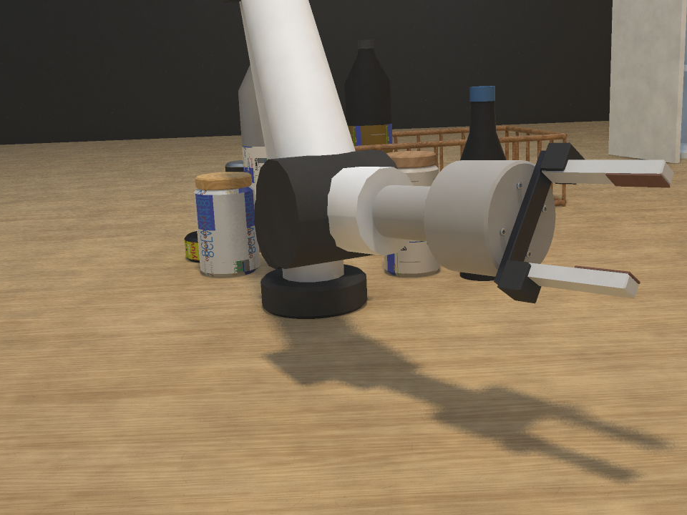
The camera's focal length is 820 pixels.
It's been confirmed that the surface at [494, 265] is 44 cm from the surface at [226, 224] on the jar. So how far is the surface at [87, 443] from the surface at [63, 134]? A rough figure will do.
250 cm
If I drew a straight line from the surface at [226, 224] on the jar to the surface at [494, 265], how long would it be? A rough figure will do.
44 cm
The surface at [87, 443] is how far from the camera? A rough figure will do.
45 cm
